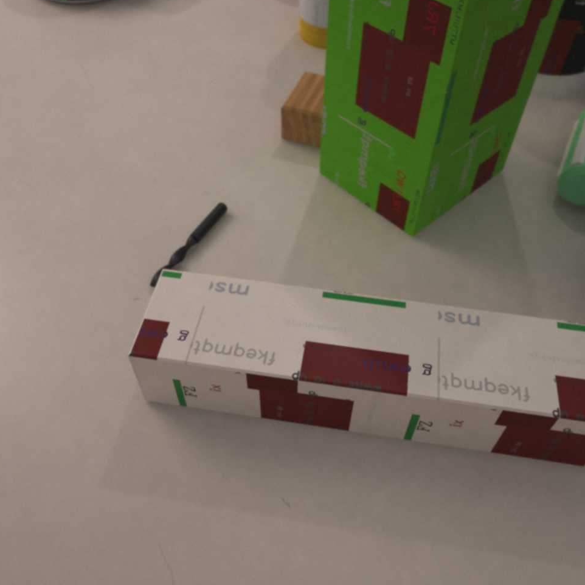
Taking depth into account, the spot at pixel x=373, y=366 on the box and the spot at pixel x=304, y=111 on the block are 17 cm apart.
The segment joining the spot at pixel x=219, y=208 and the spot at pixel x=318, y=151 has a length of 7 cm.
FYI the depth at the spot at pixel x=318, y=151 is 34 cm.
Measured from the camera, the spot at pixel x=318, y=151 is 34 cm away.
